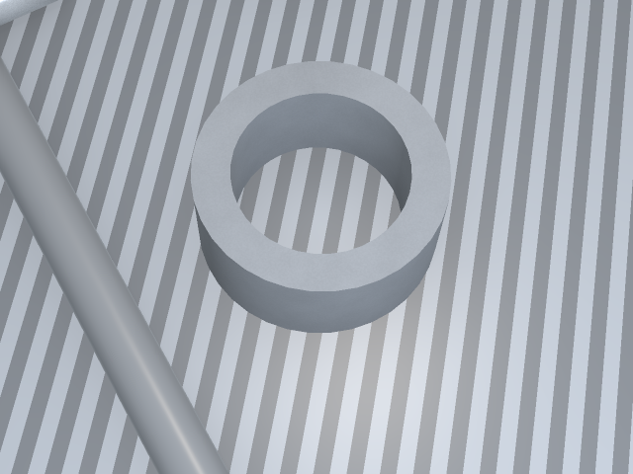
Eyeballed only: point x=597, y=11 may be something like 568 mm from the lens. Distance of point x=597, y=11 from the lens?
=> Estimated at 590 mm.
